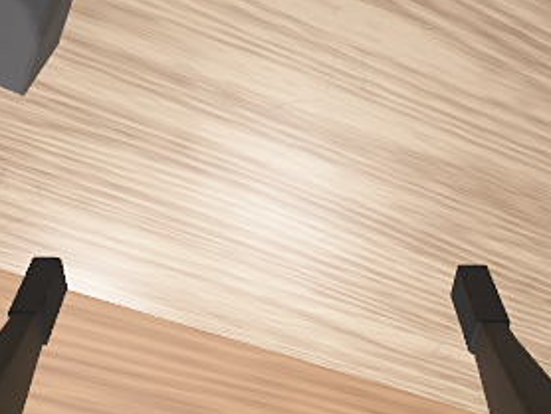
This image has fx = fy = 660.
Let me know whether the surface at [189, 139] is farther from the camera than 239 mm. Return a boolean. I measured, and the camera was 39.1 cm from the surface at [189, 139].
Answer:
true
